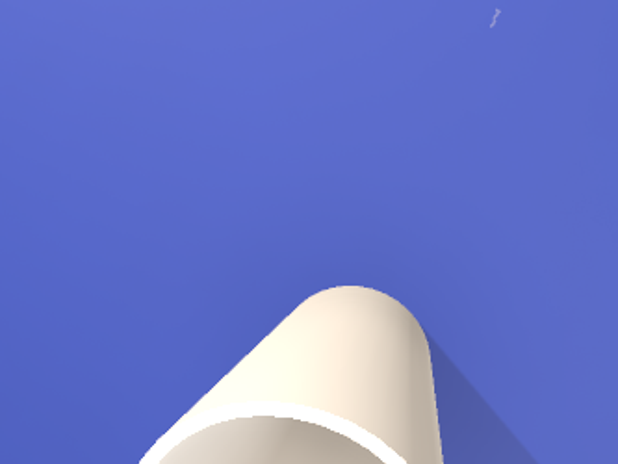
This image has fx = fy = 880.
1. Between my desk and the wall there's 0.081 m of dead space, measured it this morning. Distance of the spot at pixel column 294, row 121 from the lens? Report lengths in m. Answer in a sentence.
It's roughly 0.269 m from the lens.
